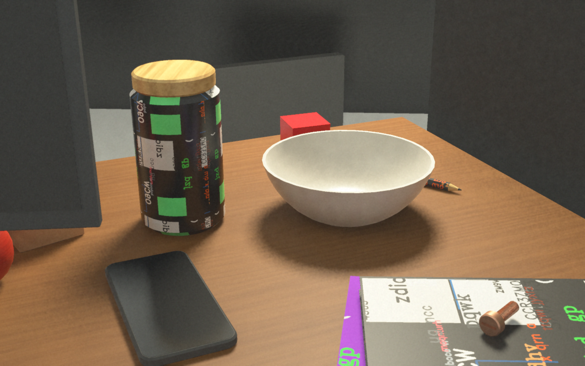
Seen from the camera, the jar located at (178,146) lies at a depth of 25.1 in.
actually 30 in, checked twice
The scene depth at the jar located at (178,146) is 30 in.
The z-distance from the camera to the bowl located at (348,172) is 36.1 in.
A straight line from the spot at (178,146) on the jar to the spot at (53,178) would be 10.7 in long.
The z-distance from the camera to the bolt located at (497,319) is 22.1 in.
